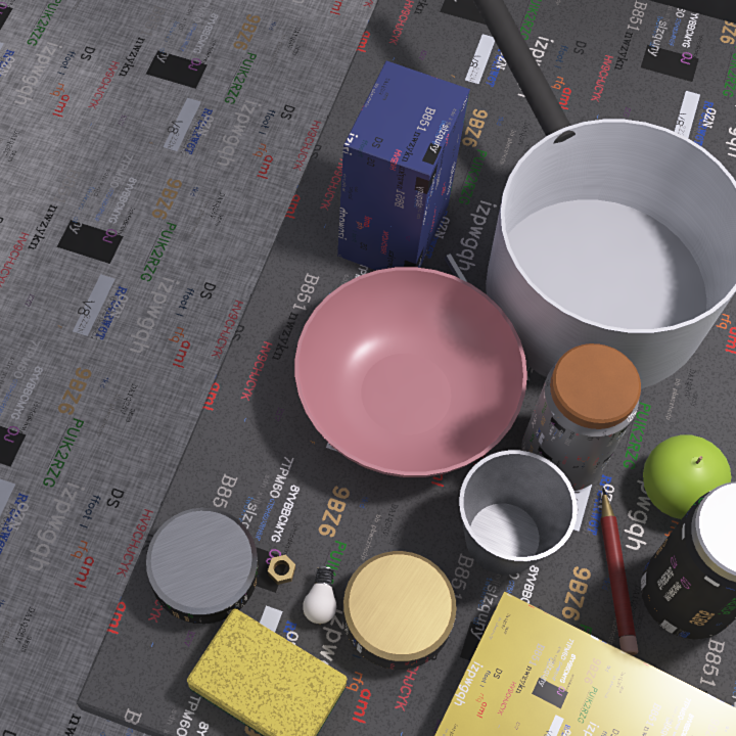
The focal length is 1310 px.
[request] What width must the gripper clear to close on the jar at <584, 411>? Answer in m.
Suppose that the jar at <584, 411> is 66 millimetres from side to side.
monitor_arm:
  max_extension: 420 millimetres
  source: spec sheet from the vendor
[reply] 0.066 m
